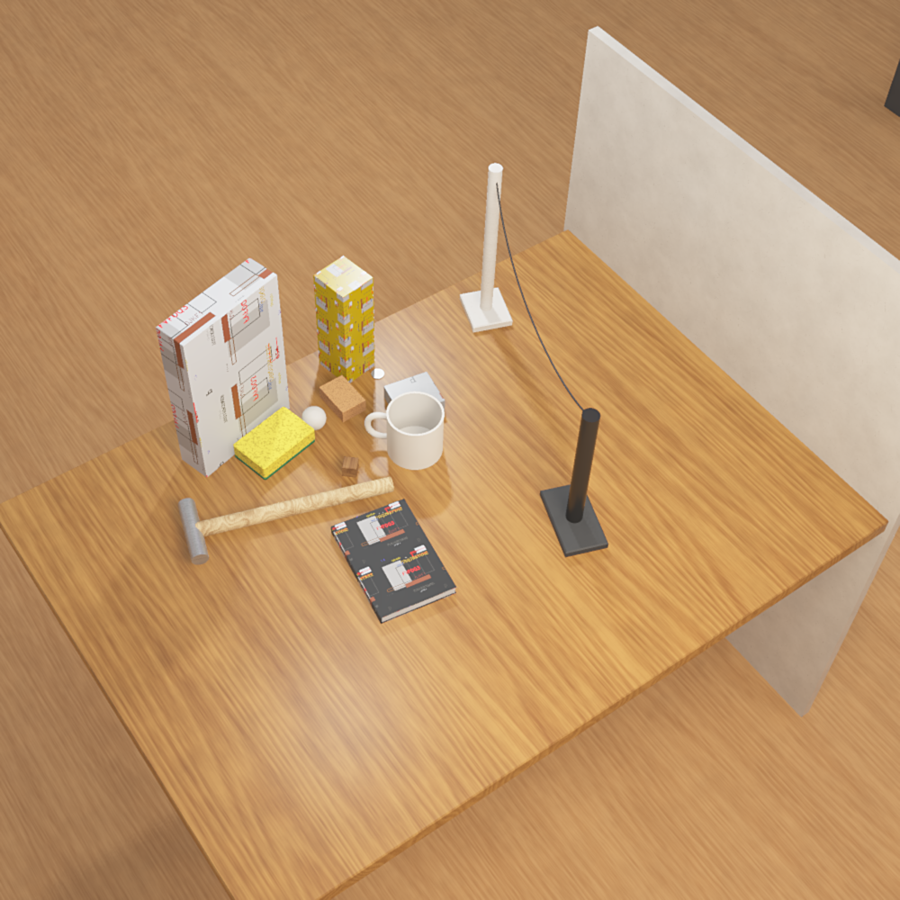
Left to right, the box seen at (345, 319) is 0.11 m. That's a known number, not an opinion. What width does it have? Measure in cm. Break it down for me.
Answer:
Physical span ~ 11.0 cm (your figure)
No estimate is needed, so the answer is 11.0 cm.
